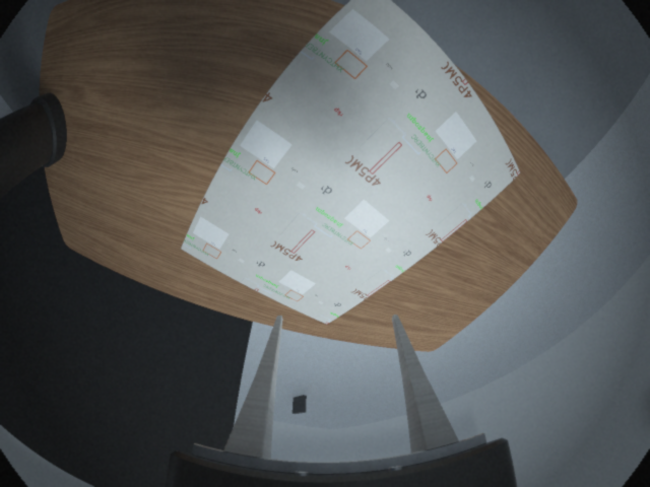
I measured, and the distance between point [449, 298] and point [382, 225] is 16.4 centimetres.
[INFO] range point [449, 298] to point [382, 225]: 16.4 centimetres
